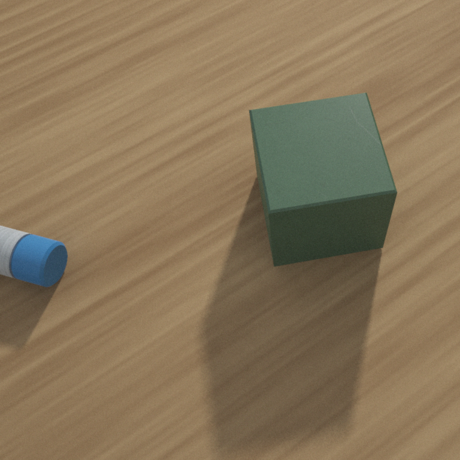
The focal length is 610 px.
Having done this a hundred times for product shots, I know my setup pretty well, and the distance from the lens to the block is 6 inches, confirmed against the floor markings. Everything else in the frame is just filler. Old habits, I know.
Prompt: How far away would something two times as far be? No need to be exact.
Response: Going by the figure you gave, it's 12 inches.

